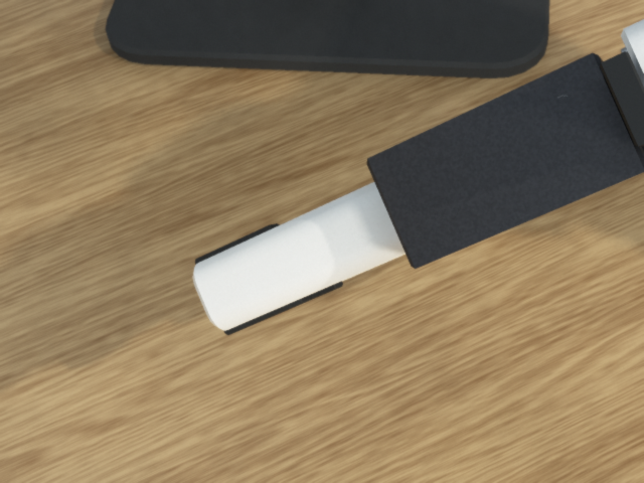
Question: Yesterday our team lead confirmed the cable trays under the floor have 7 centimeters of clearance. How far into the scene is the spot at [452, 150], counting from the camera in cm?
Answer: Roughly 24.6 centimeters

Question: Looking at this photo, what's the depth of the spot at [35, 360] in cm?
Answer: Roughly 41.4 centimeters

